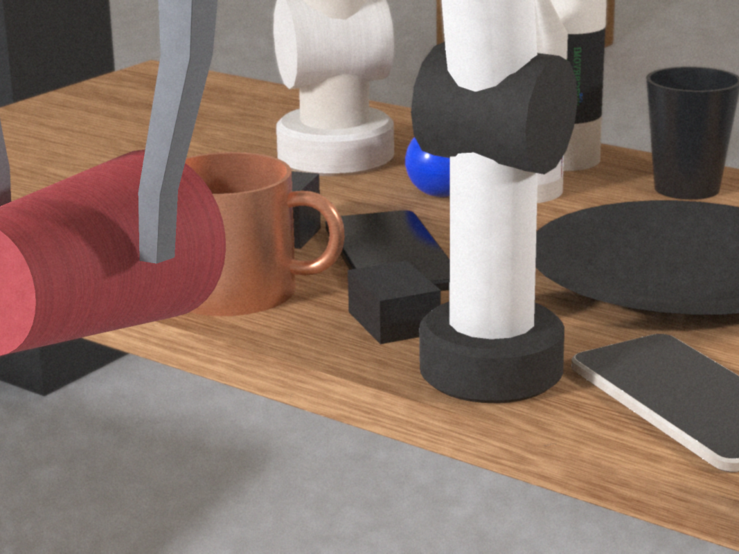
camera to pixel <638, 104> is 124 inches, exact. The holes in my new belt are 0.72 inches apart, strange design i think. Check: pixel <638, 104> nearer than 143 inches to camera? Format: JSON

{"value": true}

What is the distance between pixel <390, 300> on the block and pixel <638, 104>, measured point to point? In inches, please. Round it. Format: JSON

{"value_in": 97}

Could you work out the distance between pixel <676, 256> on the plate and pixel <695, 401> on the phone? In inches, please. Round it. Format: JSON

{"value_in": 7}

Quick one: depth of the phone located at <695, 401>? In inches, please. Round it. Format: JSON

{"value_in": 28}

